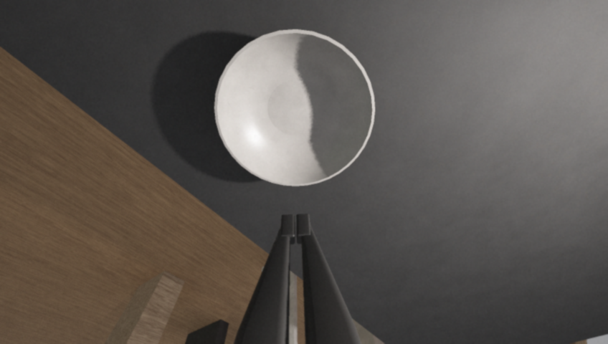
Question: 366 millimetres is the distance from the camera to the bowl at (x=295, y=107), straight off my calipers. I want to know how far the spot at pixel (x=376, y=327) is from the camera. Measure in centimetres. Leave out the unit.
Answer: 80.5

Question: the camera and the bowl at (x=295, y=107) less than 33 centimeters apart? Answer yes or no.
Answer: no

